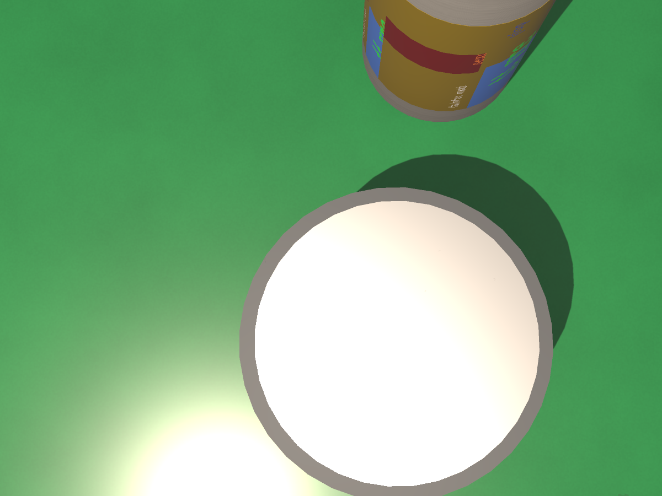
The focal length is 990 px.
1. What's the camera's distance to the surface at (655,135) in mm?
around 346 mm
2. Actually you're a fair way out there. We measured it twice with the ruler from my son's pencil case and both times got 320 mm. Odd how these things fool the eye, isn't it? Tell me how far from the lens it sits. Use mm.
320 mm
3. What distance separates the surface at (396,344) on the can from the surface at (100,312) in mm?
around 135 mm
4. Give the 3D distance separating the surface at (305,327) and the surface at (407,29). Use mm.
around 85 mm
